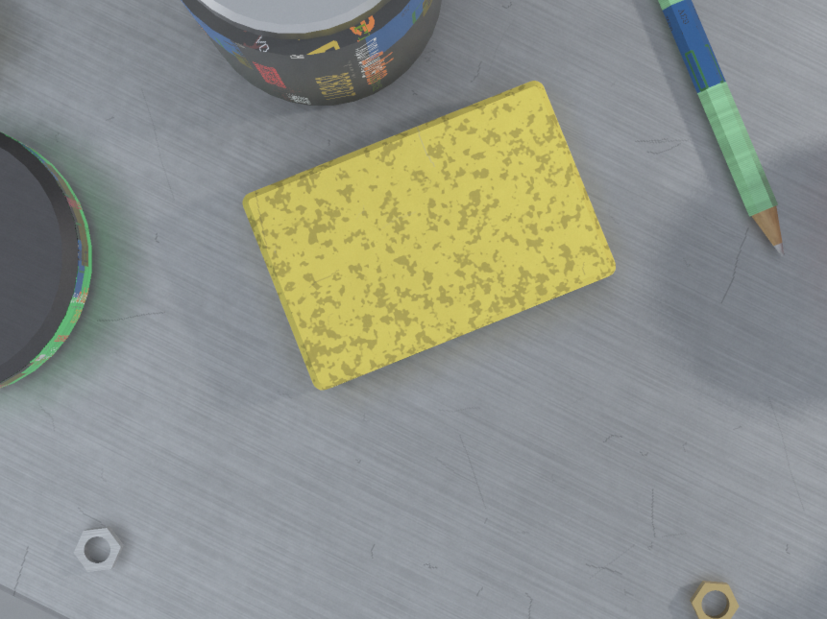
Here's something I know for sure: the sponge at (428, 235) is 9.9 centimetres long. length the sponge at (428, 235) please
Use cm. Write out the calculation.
Real size ≈ 9.9 cm (as stated)
Answer: 9.9 cm
